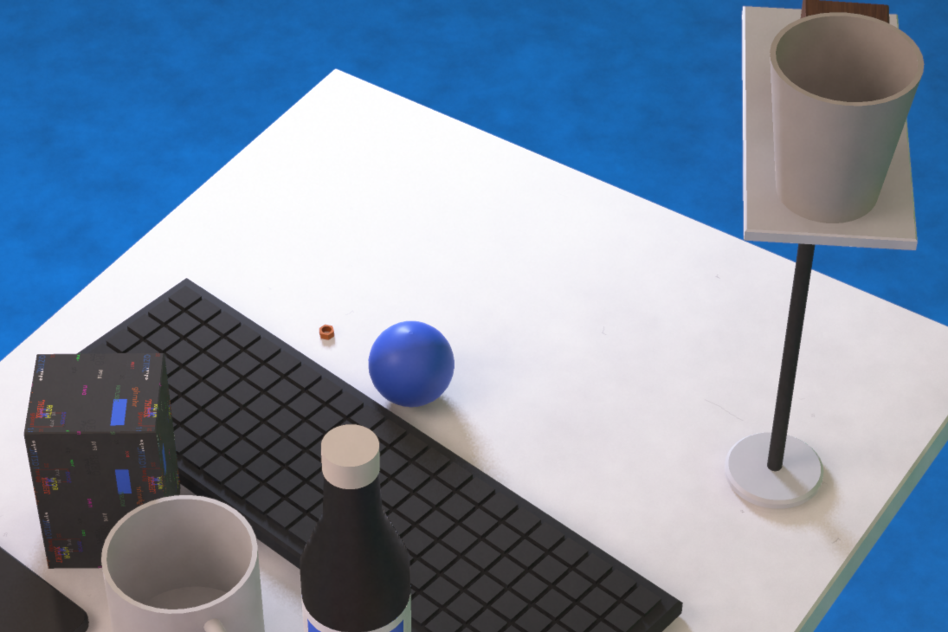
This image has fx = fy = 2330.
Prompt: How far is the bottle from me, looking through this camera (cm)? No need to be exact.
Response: 124

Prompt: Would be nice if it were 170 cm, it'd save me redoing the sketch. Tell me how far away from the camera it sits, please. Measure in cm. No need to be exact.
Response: 124

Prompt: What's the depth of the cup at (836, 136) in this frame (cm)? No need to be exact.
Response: 118

